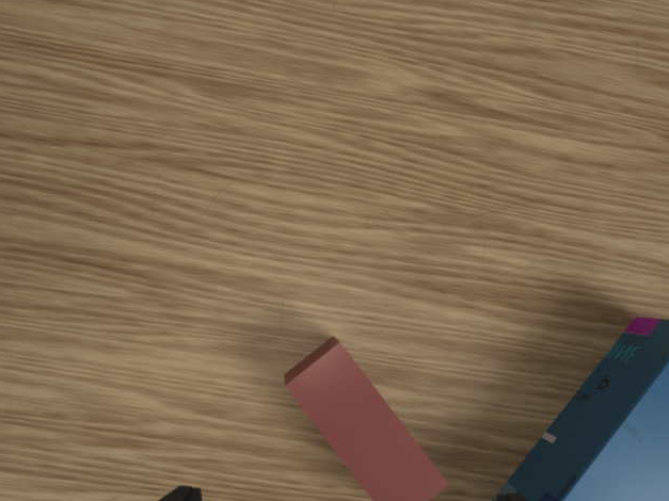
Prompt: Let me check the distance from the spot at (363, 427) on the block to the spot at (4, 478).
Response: about 159 millimetres

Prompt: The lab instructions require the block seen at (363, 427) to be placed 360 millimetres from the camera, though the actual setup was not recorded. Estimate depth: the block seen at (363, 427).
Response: about 226 millimetres

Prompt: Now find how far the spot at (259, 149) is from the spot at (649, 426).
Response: about 209 millimetres

